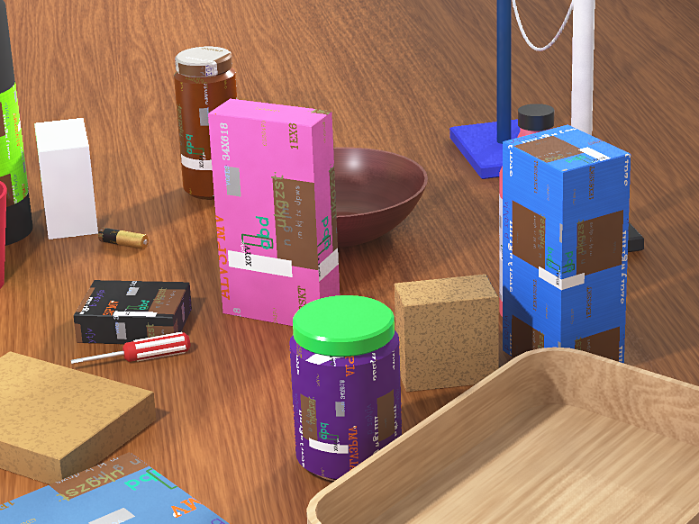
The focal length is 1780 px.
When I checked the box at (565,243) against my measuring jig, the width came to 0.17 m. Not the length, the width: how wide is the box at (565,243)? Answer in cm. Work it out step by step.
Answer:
Actual size = 17.0 cm (given)
So the width is 17.0 cm.
